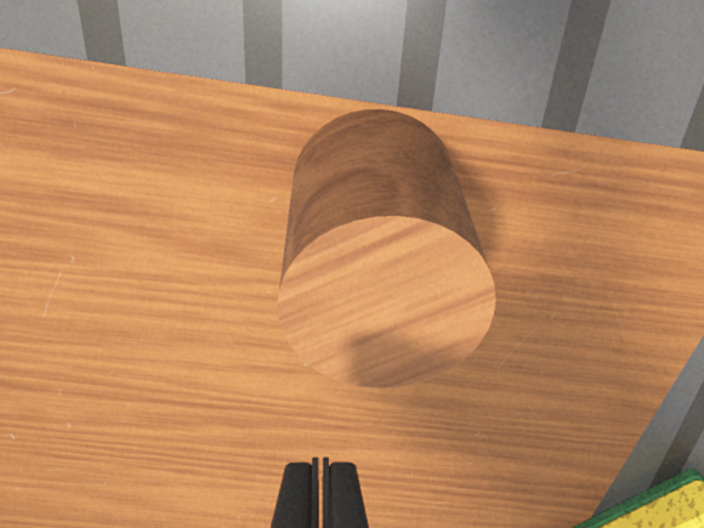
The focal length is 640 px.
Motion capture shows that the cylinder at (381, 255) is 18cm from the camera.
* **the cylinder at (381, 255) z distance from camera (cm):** 18
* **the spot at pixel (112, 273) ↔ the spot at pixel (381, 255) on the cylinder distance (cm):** 15.2
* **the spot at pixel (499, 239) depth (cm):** 27.4
